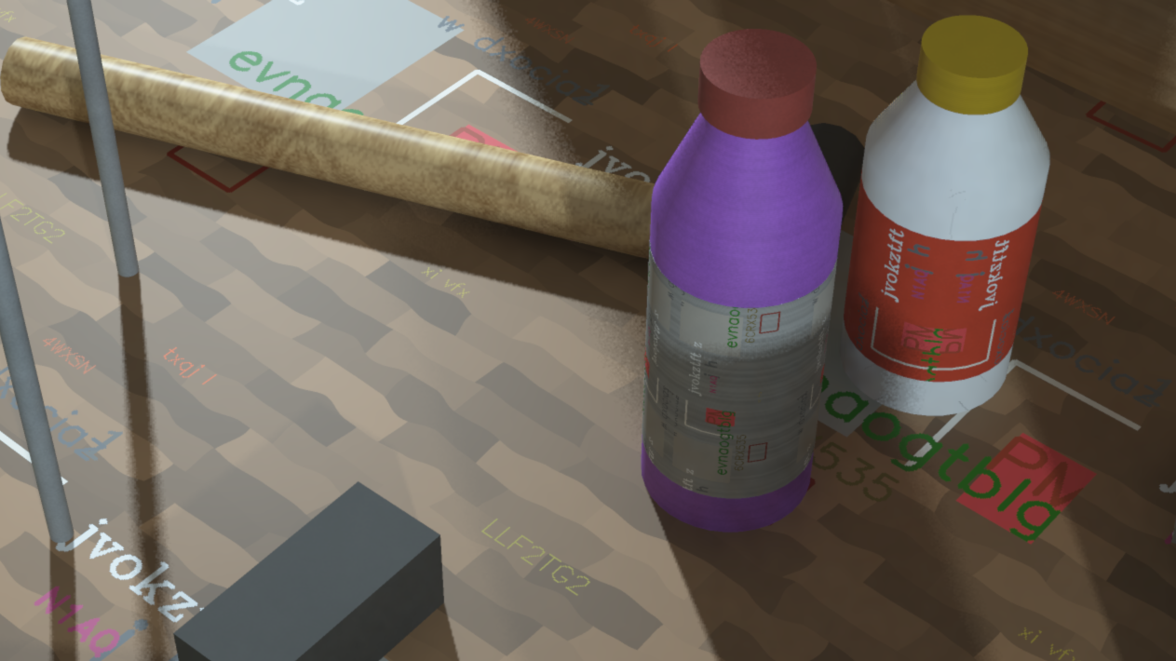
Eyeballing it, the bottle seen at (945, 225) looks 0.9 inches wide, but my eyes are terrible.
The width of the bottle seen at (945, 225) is 2.1 inches.
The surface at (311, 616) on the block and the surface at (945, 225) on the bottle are 8.4 inches apart.
